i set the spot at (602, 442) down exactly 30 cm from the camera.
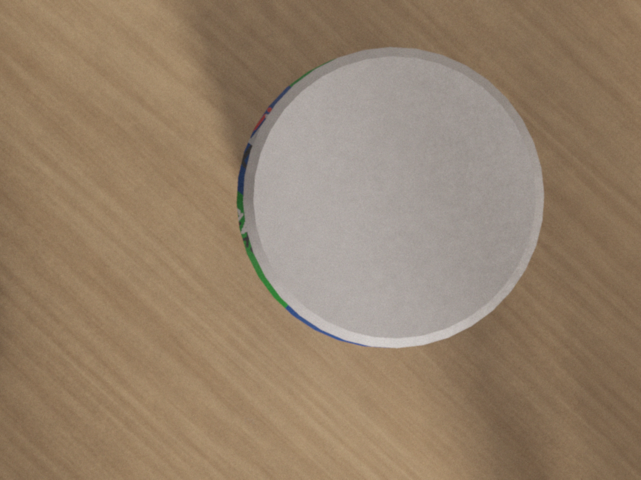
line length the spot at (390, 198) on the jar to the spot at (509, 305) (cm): 12.4
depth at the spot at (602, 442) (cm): 30
